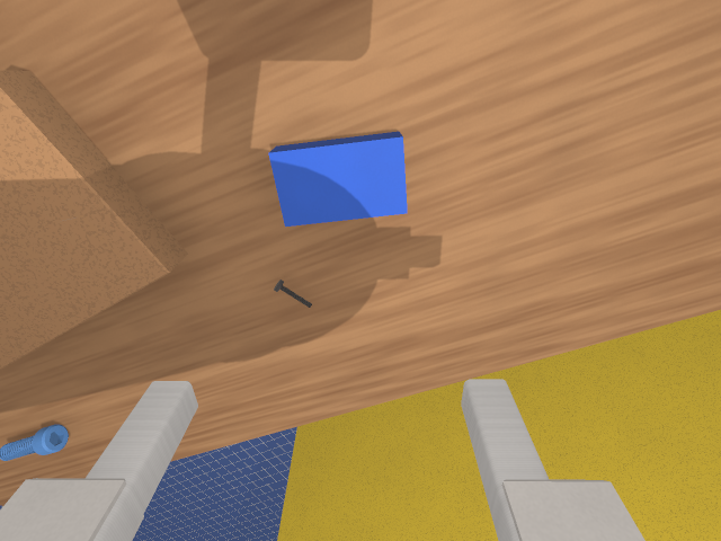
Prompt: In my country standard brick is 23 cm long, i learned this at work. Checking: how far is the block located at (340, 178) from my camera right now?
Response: 16.5 cm, roughly.

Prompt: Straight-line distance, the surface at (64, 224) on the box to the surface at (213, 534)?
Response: approx 228.4 cm

